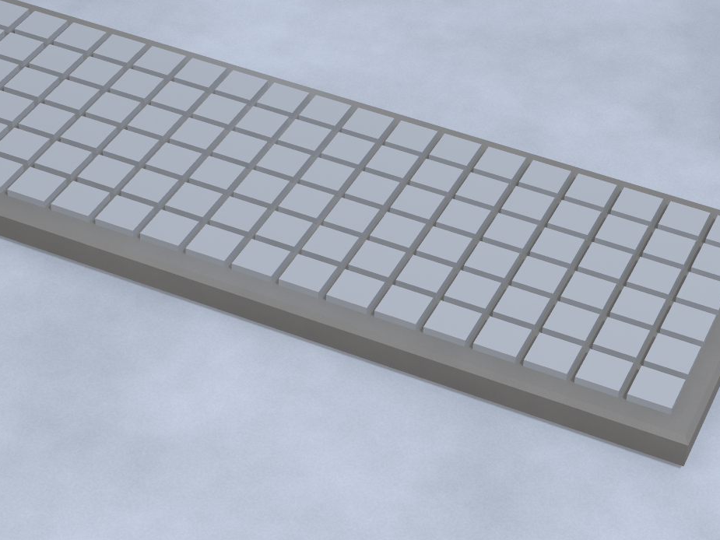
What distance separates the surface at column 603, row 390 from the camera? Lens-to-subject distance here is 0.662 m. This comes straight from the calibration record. 0.662 m
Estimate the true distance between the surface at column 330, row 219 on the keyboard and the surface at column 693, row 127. about 0.181 m
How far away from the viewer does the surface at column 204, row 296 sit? about 0.706 m
